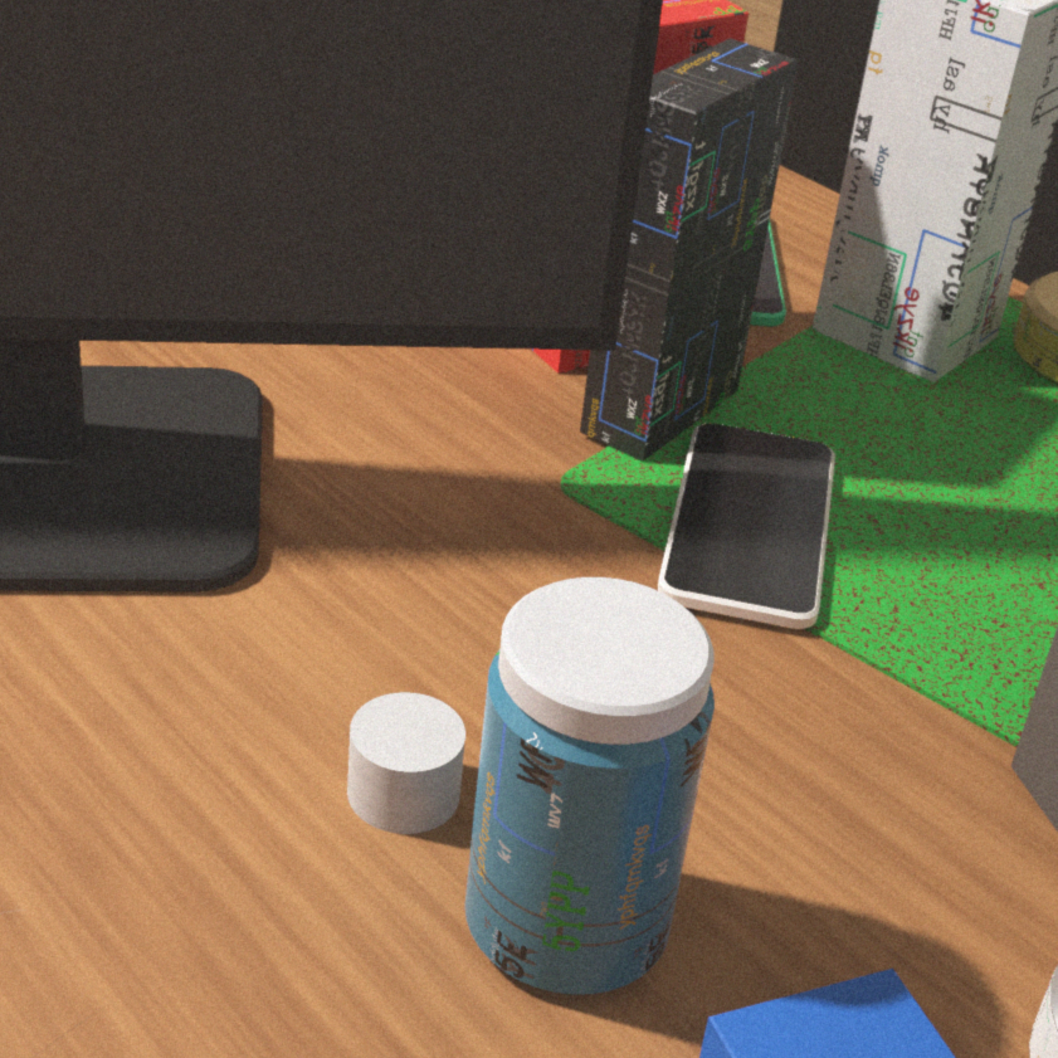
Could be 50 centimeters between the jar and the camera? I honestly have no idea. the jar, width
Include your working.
Distance: about 55.1 cm
Edges: (478, 774), (695, 797)
Apparent size = sqrt((695 - 478)^2 + (797 - 774)^2) = 218 px
Focal length: about 1780 px
True size = distance * apparent size / focal length = 55.1 * 218 / 1780 = 6.7 cm
